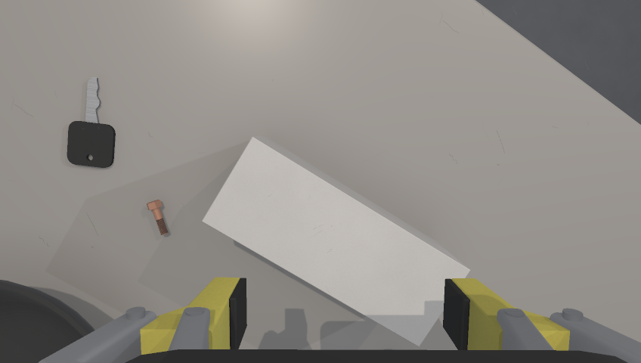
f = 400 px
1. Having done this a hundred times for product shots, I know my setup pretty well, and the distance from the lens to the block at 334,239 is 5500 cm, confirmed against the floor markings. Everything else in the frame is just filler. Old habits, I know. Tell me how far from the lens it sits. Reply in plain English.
Roughly 20.7 cm. The 5500 cm figure must have the wrong number or unit.
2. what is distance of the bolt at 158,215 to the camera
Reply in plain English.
About 25.4 cm.
